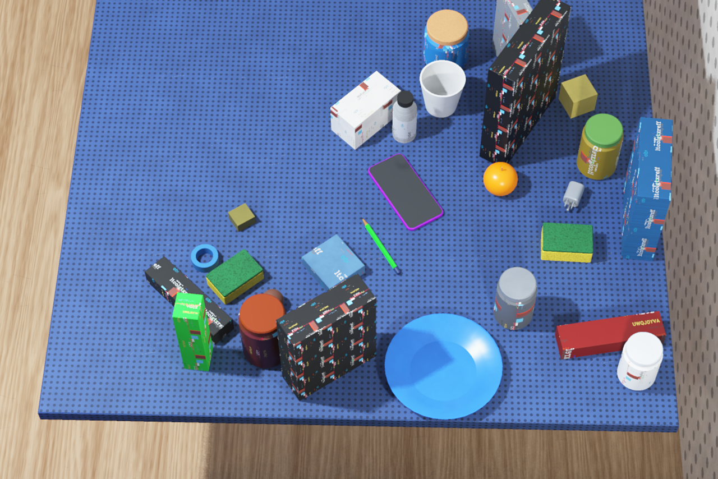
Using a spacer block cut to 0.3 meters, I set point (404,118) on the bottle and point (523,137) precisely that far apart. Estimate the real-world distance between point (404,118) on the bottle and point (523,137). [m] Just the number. 0.3
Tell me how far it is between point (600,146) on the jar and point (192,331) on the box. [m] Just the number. 1.05
